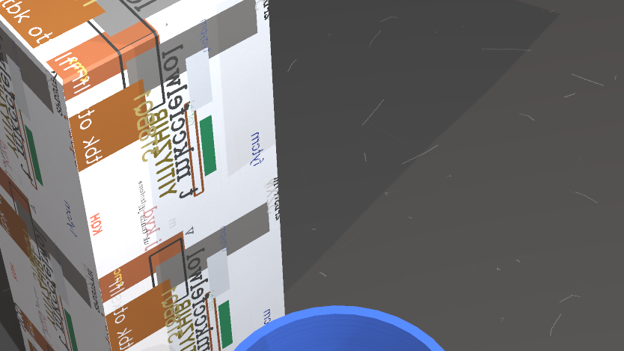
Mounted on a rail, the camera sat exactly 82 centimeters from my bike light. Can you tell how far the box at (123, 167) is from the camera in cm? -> 46.3 centimeters
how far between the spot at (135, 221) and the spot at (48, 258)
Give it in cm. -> 5.3 centimeters
